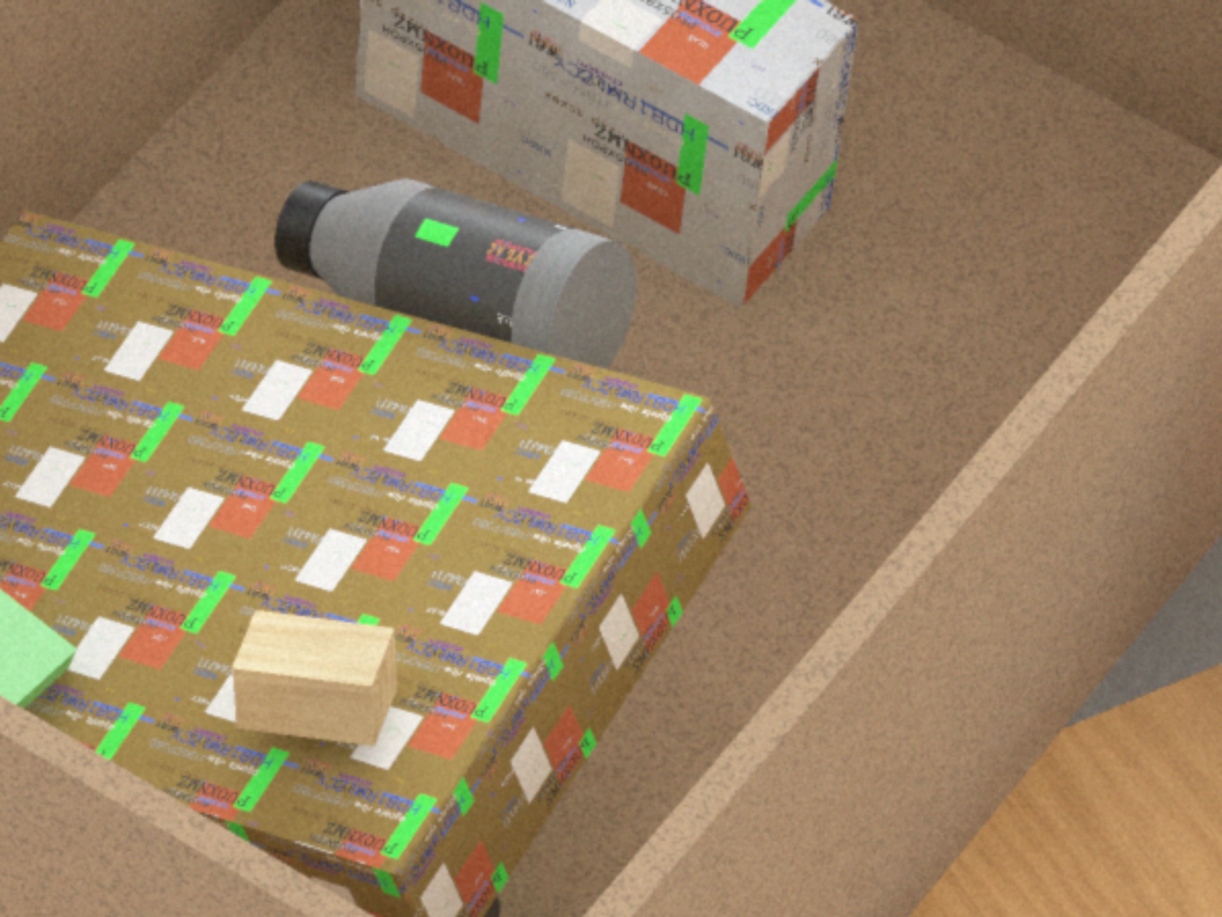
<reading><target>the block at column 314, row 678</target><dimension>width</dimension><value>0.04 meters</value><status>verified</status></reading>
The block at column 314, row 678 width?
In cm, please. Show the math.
Real size = 4.0 cm (your figure)
So the width is 4.0 cm.
